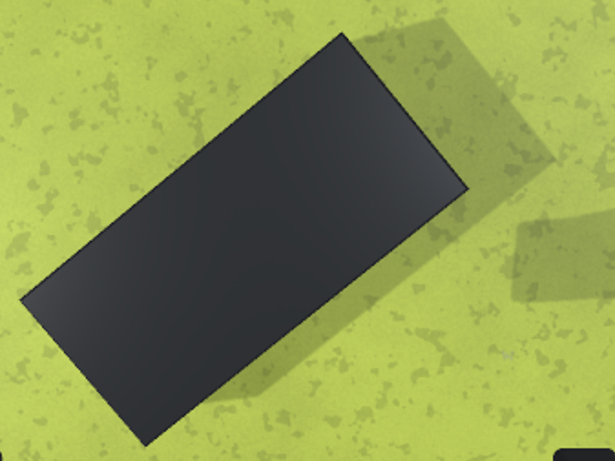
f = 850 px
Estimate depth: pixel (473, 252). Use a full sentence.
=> Pixel (473, 252) sits 19.2 centimeters from the camera.
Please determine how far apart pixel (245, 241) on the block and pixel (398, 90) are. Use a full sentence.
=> The Euclidean distance from pixel (245, 241) on the block to pixel (398, 90) measures 5 centimeters.
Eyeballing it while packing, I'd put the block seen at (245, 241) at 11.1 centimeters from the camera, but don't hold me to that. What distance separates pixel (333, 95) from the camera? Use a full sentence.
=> The camera is separated from pixel (333, 95) by 16.6 centimeters.
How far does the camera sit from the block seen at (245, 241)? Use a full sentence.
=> The depth of the block seen at (245, 241) is 17.1 centimeters.
